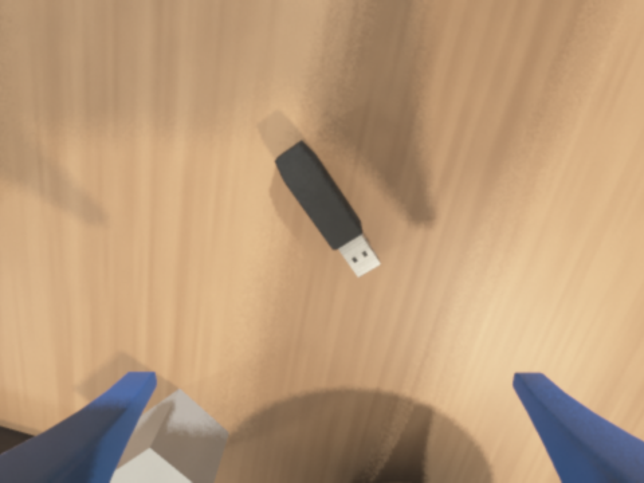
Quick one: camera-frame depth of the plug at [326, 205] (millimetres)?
116 millimetres
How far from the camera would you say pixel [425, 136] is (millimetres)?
120 millimetres
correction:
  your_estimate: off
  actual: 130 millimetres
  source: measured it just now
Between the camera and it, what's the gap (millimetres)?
130 millimetres
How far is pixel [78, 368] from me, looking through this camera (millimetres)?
167 millimetres
